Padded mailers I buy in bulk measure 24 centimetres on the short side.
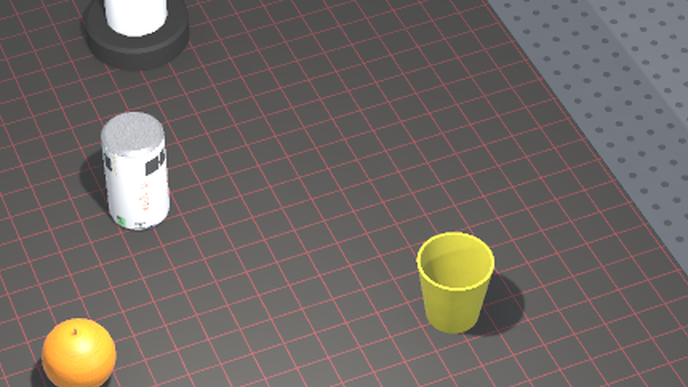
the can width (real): 6 centimetres
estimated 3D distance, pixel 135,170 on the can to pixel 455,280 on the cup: 35 centimetres
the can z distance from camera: 216 centimetres
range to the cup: 214 centimetres
